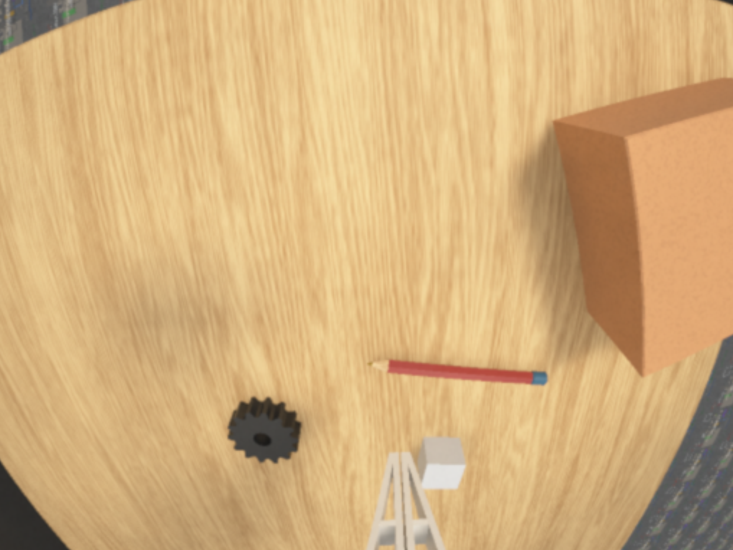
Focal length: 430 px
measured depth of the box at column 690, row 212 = 5.1 inches
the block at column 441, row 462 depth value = 9.2 inches
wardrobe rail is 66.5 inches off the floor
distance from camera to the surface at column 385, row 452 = 10.2 inches
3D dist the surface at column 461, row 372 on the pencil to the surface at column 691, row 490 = 101.1 inches
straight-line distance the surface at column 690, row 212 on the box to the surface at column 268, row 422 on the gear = 8.9 inches
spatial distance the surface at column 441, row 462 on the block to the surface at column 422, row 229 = 5.3 inches
